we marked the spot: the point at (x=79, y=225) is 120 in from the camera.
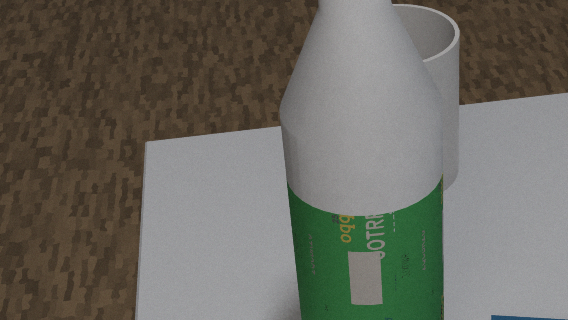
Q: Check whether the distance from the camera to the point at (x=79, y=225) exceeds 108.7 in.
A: Yep
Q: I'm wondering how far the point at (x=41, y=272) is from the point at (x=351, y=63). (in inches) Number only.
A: 95
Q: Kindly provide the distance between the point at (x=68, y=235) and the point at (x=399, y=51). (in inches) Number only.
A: 98.7
